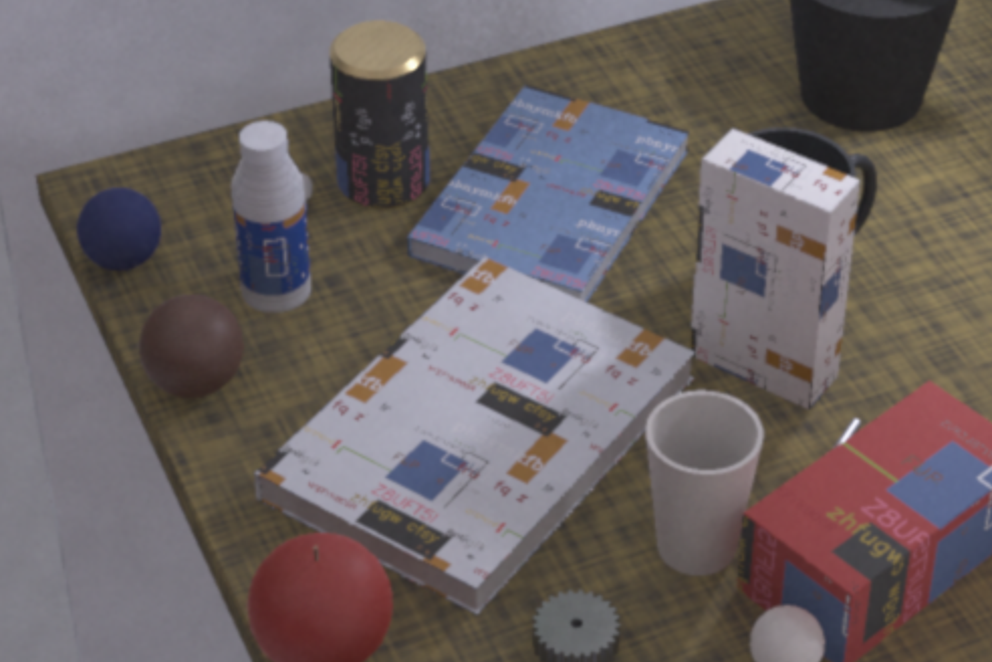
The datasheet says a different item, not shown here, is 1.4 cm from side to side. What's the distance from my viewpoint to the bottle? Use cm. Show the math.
Actual size ≈ 4.7 cm
Endpoints: (234, 219), (306, 213)
Apparent size = √((306 − 234)² + (219 − 213)²) = 72 px
Focal length ≈ 2520 px
Depth = focal length × actual size / apparent size = 2520 × 4.7 / 72 = 164.5 cm
